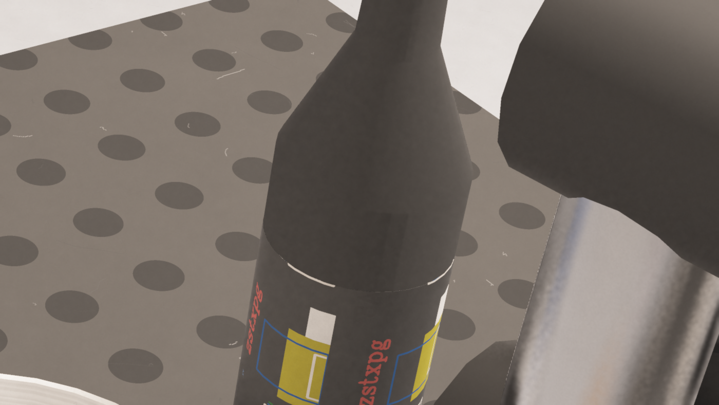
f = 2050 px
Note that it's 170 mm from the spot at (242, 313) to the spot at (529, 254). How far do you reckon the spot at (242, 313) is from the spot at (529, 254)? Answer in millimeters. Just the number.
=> 170
